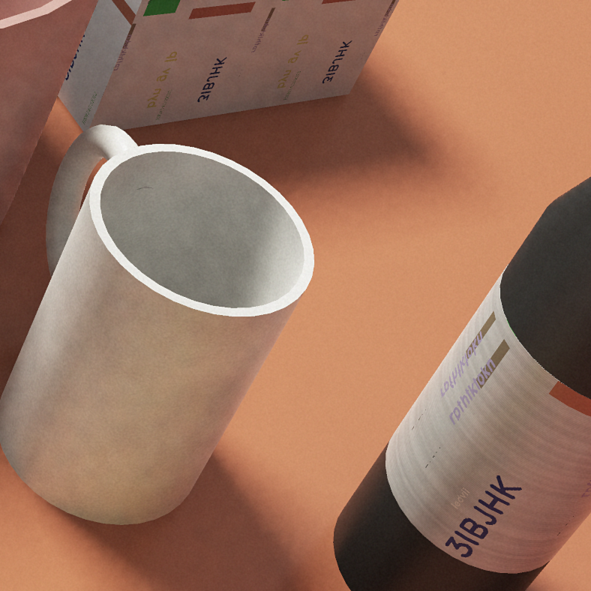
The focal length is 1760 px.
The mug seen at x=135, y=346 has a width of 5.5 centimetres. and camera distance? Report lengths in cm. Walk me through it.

Physical span = 5.5 cm (your figure)
Endpoints: (40, 306), (261, 365)
Span in the image = √((261 - 40)² + (365 - 306)²) = 229 px
Depth = focal length × physical span / span in the image = 1760 × 5.5 / 229 = 42.3 cm
